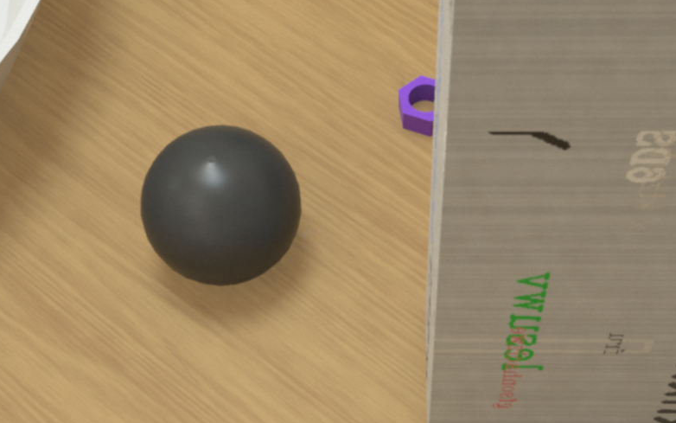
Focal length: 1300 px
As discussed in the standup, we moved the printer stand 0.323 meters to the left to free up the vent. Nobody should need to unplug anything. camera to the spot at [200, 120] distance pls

Approximately 0.336 meters.

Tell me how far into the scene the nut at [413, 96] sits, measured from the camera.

Approximately 0.333 meters.

